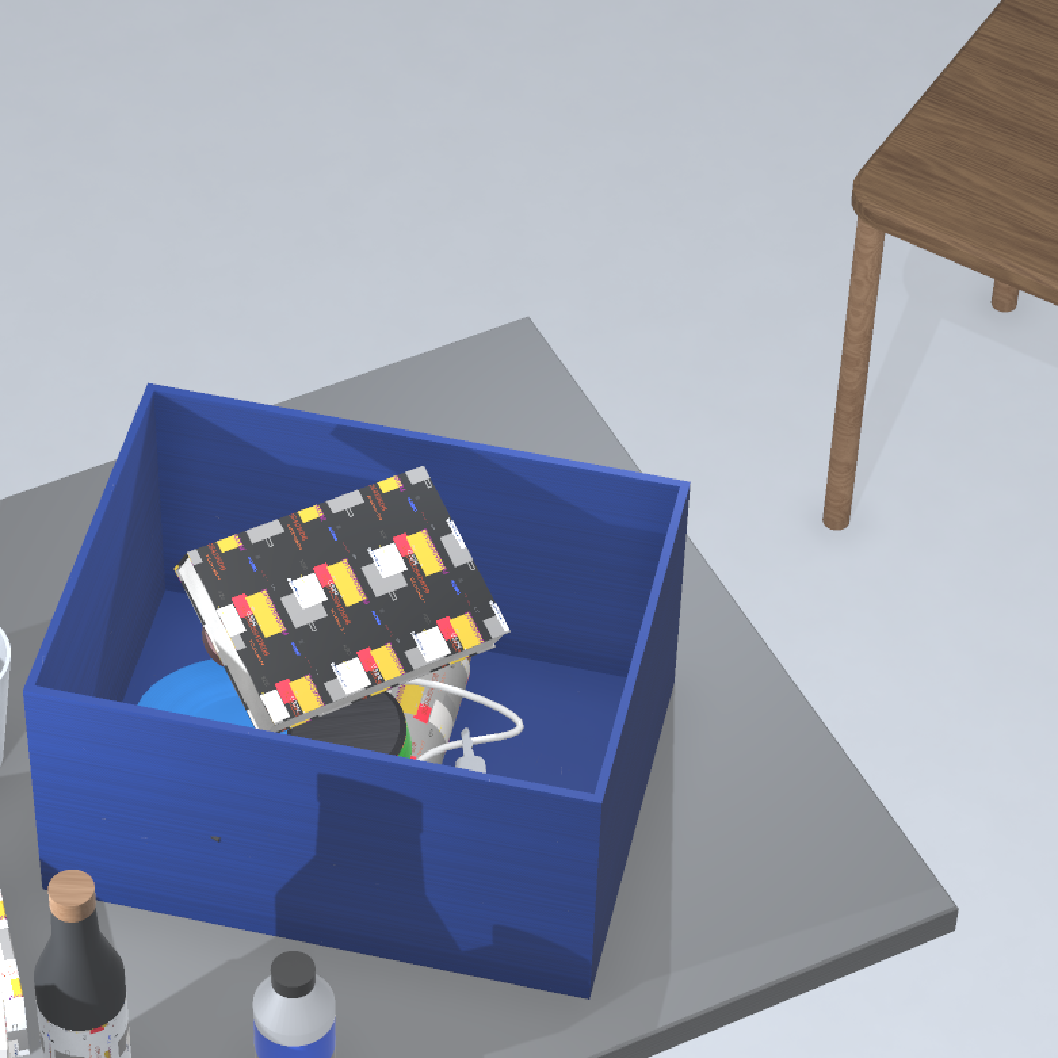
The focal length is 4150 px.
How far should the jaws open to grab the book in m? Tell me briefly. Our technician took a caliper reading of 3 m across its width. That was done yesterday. About 0.14 m, going by the photo. Is 3 m a typo?
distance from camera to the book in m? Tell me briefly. Around 2.87 m.
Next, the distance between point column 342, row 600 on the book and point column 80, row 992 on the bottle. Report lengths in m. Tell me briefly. Just about 0.34 m.
